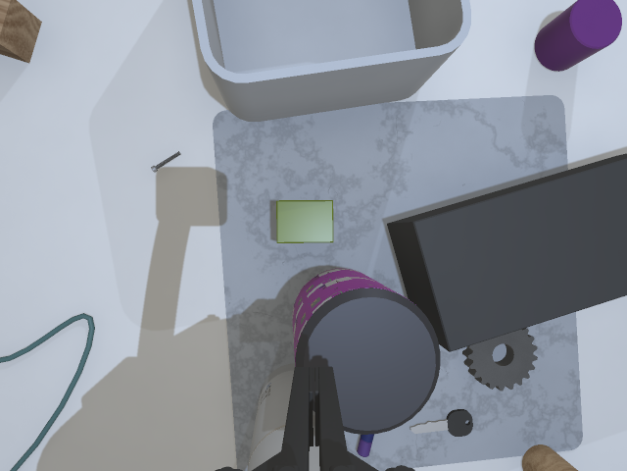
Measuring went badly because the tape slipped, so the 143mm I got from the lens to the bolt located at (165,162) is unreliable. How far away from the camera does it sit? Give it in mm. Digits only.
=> 290
